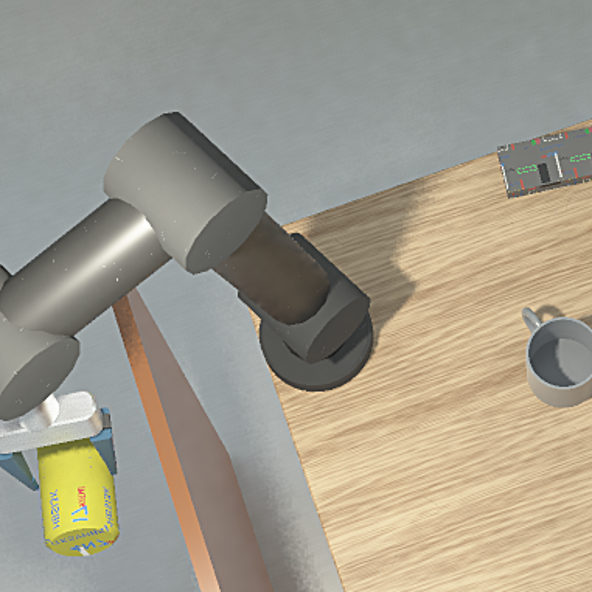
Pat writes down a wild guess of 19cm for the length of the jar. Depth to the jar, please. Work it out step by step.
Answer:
True size ≈ 11.9 cm
Edge pixels: (72, 442), (83, 555)
Apparent size = sqrt((83 - 72)^2 + (555 - 442)^2) = 114 px
Focal length ≈ 2110 px
Depth = focal length * true size / apparent size = 2110 * 11.9 / 114 = 220.3 cm
